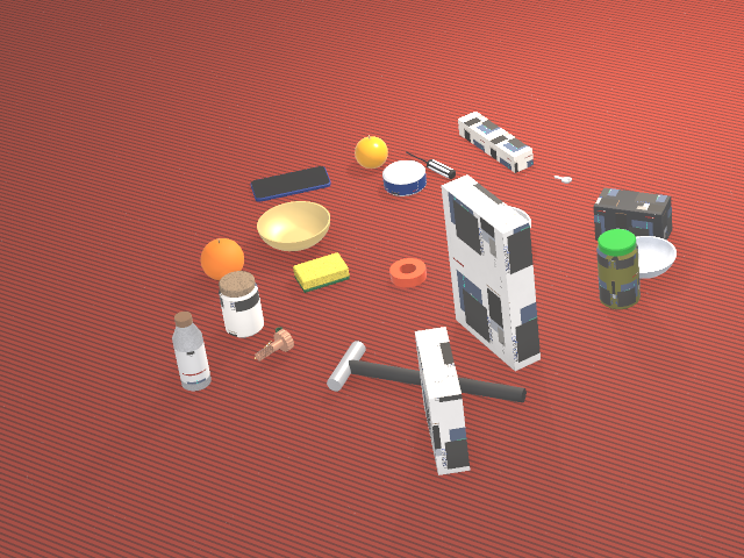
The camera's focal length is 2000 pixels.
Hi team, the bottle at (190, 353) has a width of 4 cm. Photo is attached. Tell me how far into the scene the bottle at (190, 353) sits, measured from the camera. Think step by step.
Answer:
Actual size = 4.0 cm (given)
Endpoints: (176, 353), (203, 348)
Apparent size = √((203 − 176)² + (353 − 348)²) = 27 px
Depth = focal length × actual size / apparent size = 2000 × 4.0 / 27 = 296.3 cm
